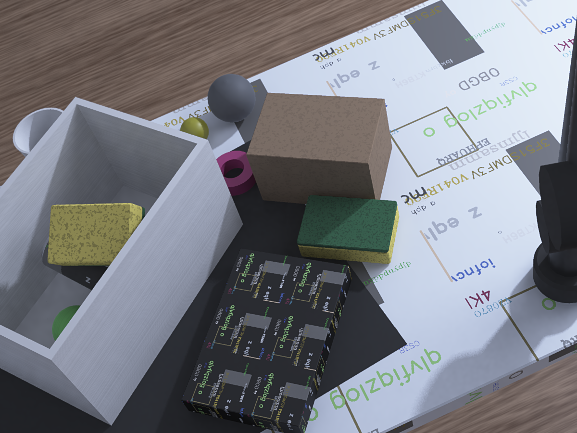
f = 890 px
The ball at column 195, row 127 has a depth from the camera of 48 in.
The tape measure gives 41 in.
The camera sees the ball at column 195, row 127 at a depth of 41 in.
